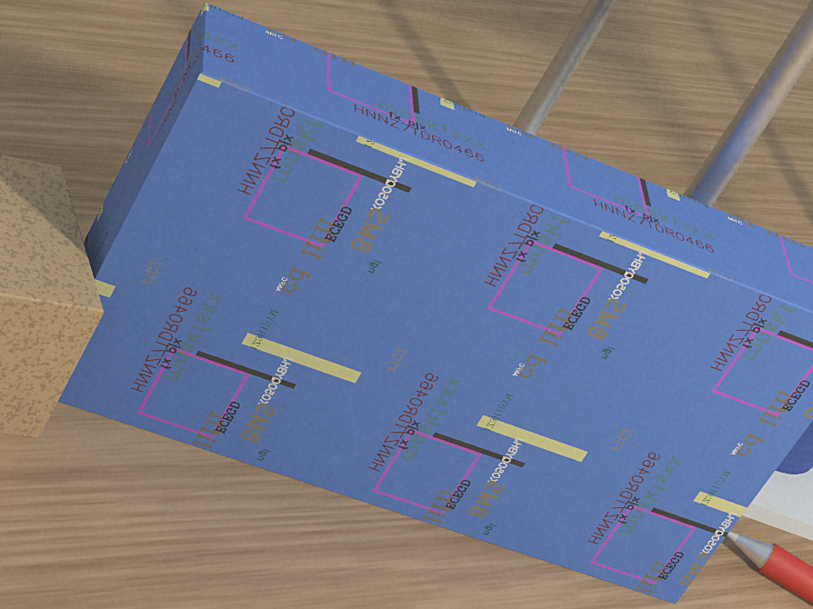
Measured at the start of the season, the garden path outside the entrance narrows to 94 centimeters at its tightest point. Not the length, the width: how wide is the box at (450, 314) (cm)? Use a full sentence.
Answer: The width of the box at (450, 314) is 19.2 centimeters.
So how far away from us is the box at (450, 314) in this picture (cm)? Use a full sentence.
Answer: The z-distance from the camera to the box at (450, 314) is 99.7 centimeters.
